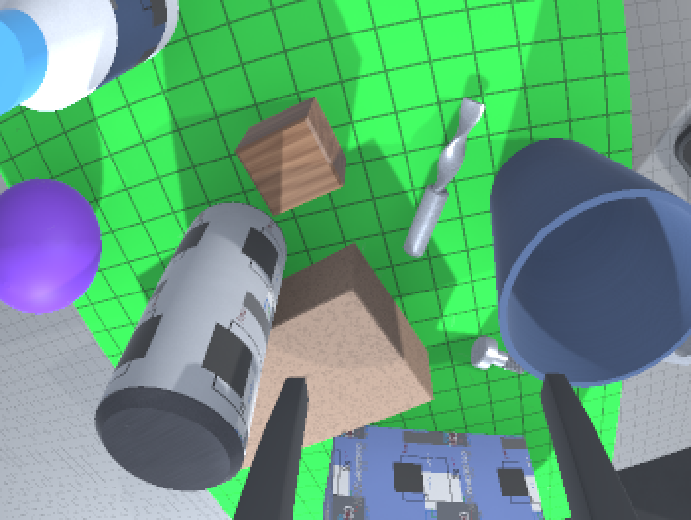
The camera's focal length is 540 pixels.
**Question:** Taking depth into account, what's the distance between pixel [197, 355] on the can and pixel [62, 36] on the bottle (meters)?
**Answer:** 0.109 m

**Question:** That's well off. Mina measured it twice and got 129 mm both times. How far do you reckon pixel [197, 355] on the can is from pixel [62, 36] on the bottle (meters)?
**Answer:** 0.129 m

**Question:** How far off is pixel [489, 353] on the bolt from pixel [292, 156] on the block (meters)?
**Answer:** 0.185 m

